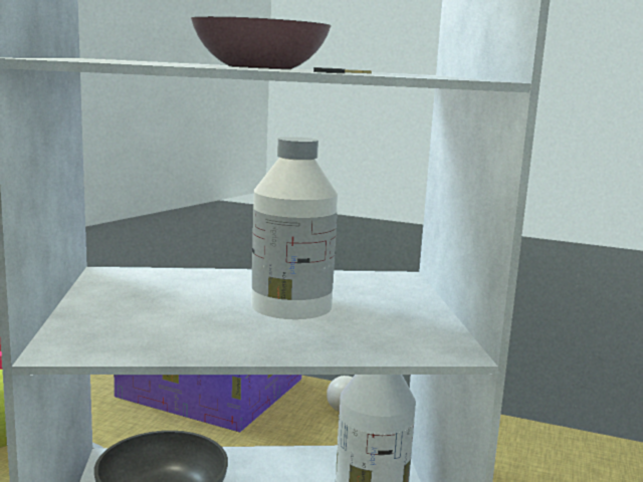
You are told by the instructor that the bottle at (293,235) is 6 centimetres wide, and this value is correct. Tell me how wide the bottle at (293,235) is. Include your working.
Actual span = 6.0 cm (given)
No estimate is needed, so the answer is 6.0 cm.
